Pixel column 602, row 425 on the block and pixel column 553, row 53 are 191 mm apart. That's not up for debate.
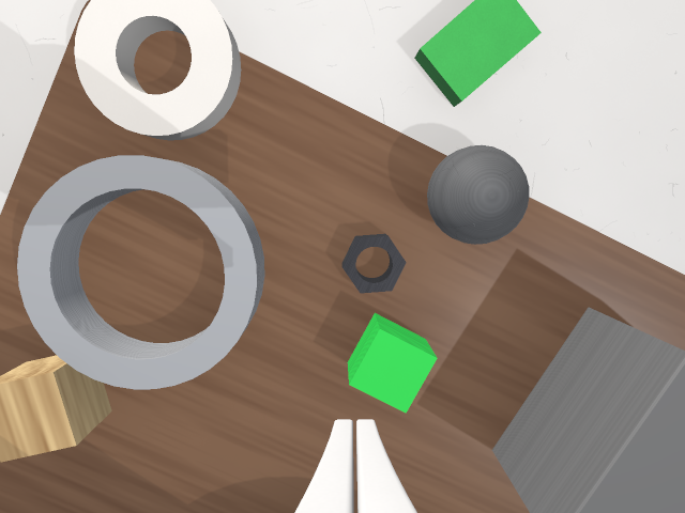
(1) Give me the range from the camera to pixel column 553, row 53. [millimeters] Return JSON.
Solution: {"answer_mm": 265}
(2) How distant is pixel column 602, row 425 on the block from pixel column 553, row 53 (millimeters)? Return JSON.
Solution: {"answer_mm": 191}
